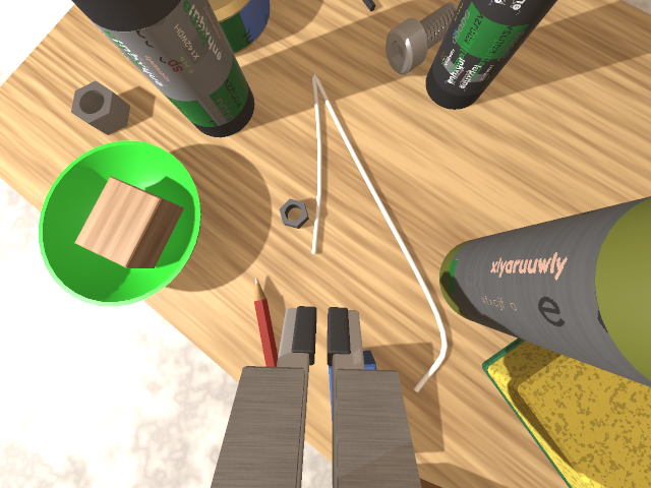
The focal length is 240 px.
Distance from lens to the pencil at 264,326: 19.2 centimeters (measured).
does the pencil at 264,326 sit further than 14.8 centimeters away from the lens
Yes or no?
Yes.
